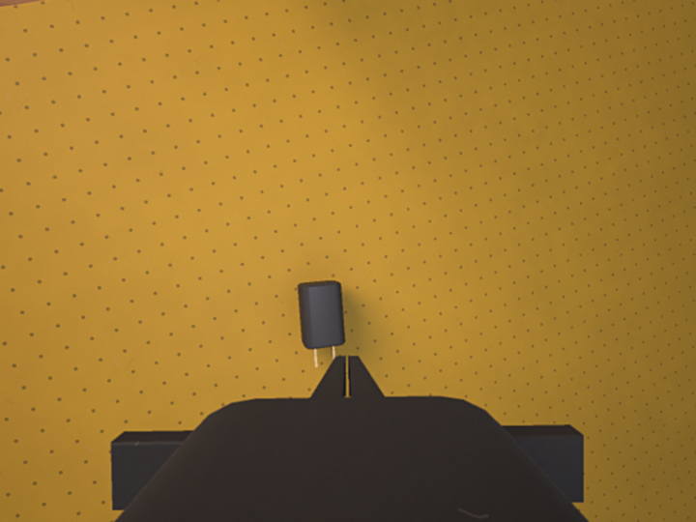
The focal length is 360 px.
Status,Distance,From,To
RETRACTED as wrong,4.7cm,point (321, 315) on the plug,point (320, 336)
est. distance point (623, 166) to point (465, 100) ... 16.9cm
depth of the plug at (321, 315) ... 23.6cm
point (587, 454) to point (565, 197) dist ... 23.2cm
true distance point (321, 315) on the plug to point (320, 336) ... 1.4cm
